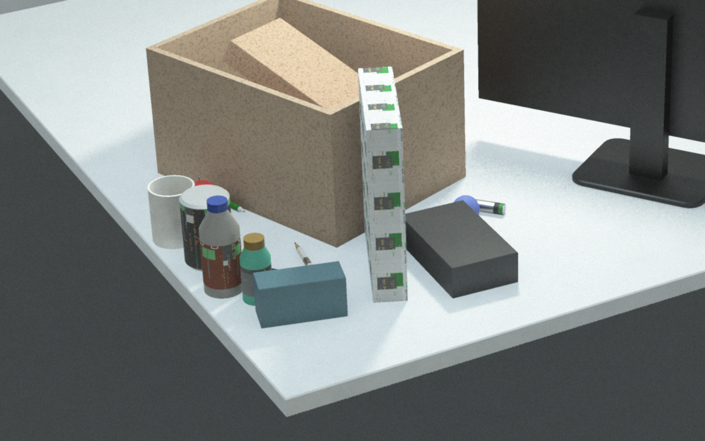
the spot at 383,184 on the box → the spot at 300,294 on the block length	0.2m
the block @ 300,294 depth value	2.8m
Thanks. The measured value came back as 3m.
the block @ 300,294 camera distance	3m
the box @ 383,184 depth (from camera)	3m
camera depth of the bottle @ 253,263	3m
